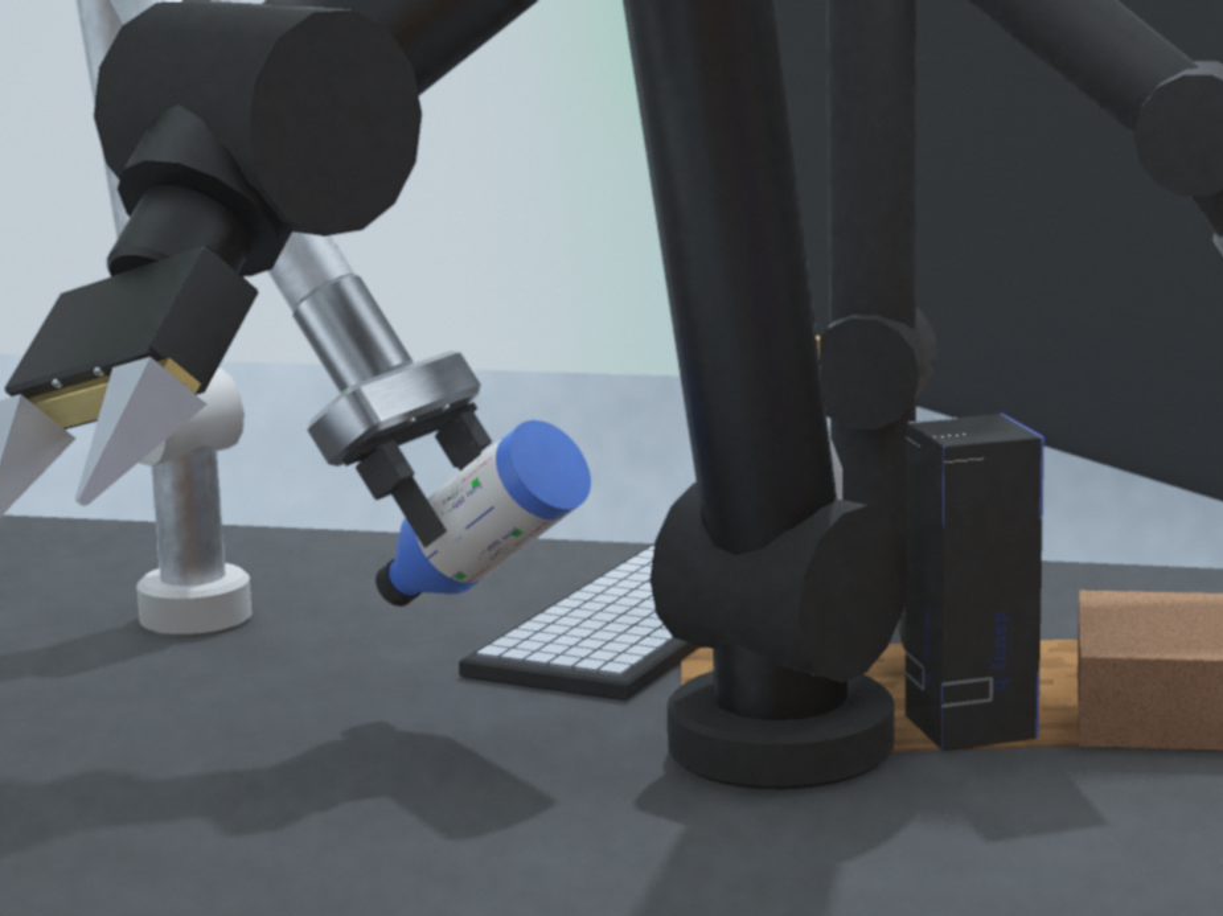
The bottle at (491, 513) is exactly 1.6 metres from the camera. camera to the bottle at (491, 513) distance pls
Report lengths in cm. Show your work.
Depth = 160.0 cm, as given
No estimate is needed, so the answer is 160.0 cm.
